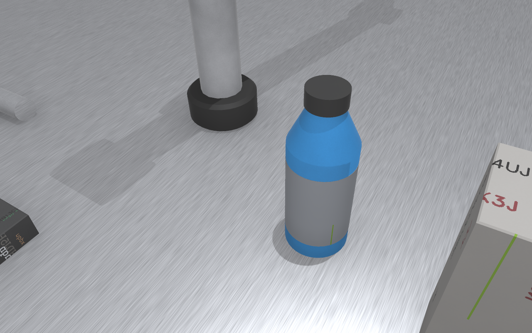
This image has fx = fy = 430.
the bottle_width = 5 cm
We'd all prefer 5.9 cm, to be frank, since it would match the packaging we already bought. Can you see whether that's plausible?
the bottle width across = 5 cm
